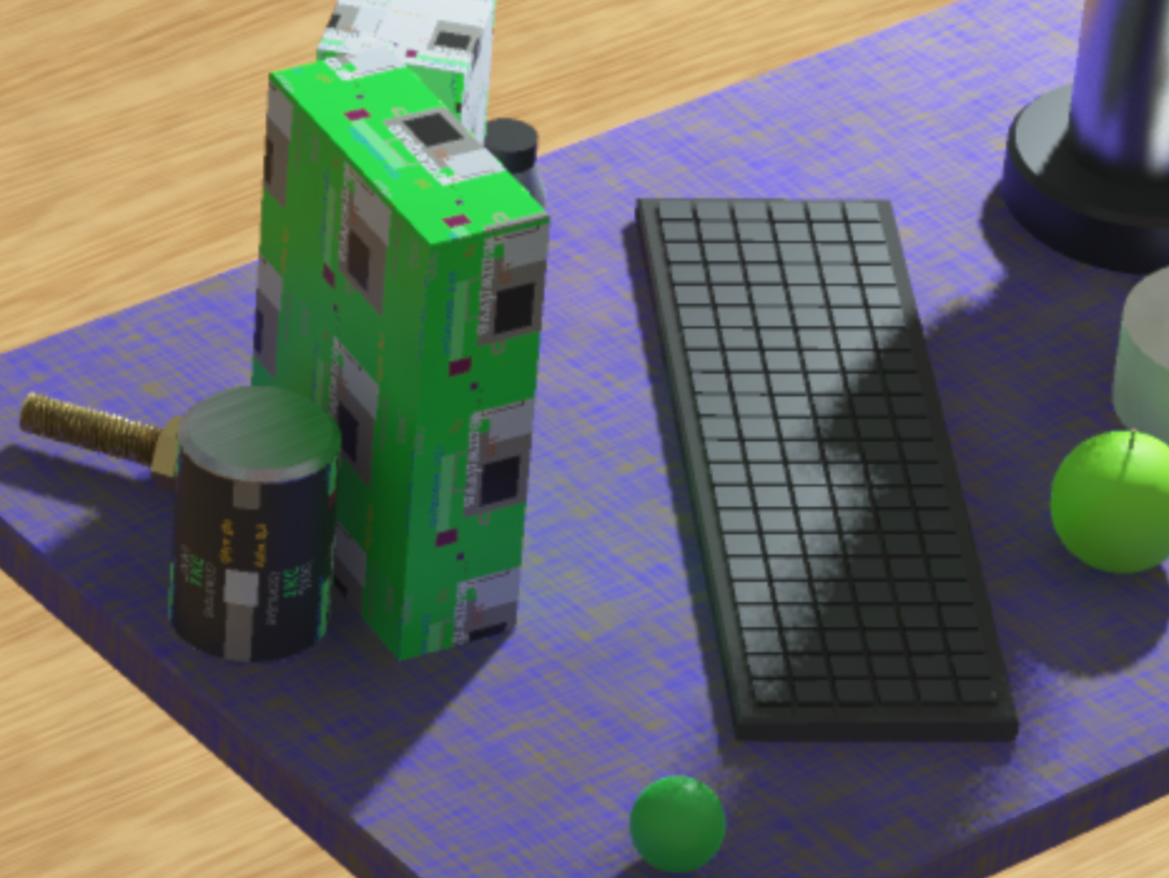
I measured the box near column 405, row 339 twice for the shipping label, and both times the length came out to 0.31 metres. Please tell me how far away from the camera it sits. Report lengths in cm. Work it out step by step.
Physical span ~ 31.0 cm, as given
Edges: (381, 639), (413, 73)
Span in pixels = sqrt((413 - 381)**2 + (639 - 73)**2) = 567 px
Focal length ~ 7050 px
Distance = focal length * physical span / span in pixels = 7050 * 31.0 / 567 = 385.4 cm
